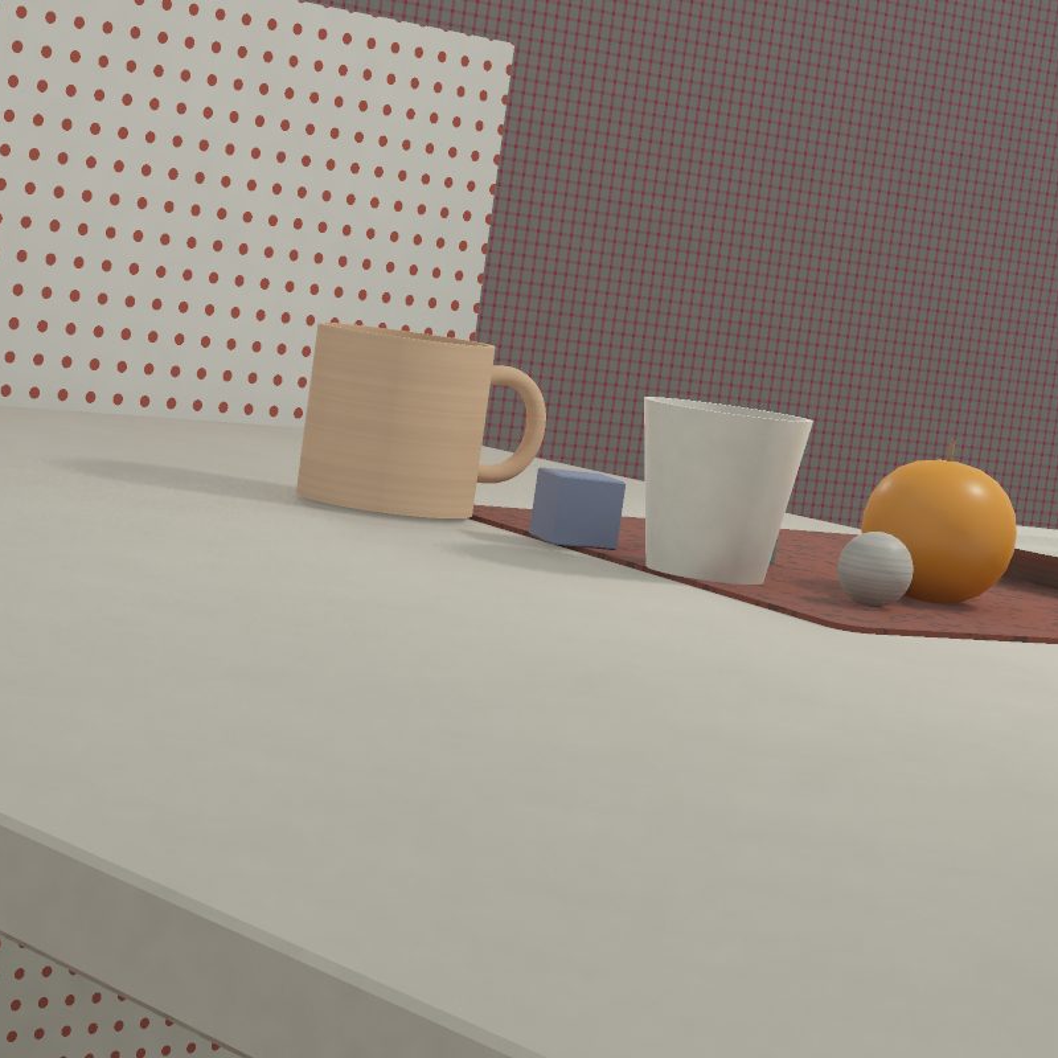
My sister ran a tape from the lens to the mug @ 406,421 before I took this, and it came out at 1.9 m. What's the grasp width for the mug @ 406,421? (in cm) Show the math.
Distance from the camera ≈ 190.0 cm (from the question)
Opposite edges: (413, 515), (436, 336)
Span in pixels = √((436 − 413)² + (515 − 336)²) = 180 px
Focal length ≈ 2880 px
True span = distance from the camera × span in pixels / focal length = 190.0 × 180 / 2880 = 11.9 cm
